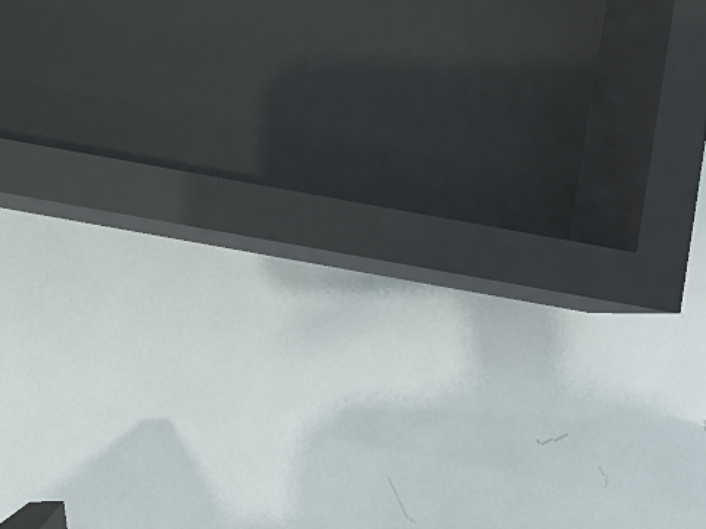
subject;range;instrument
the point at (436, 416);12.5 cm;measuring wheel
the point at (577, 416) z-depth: 12.4 cm
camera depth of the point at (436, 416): 12.5 cm
